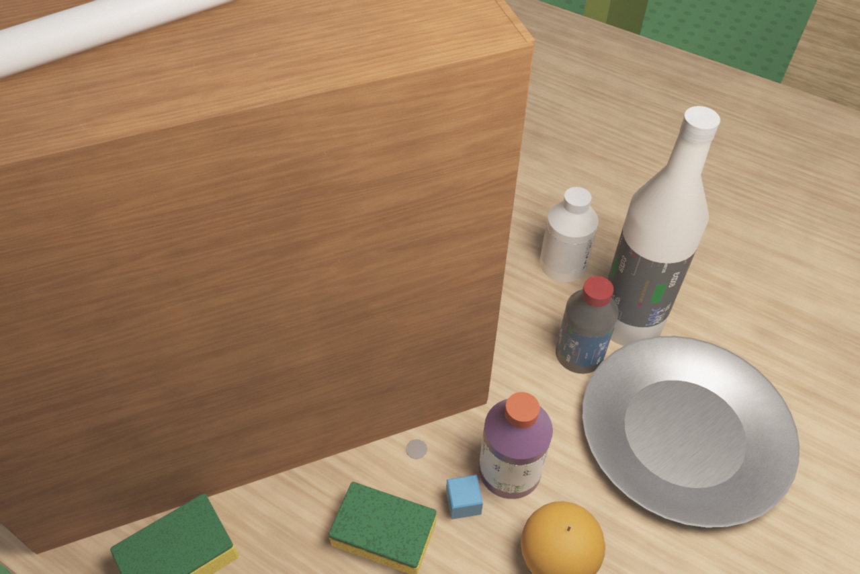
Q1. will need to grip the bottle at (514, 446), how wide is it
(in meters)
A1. 0.06

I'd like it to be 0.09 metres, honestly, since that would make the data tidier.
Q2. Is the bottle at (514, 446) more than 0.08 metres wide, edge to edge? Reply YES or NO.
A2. NO

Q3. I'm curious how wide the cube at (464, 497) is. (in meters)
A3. 0.03

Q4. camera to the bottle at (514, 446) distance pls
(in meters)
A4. 0.71

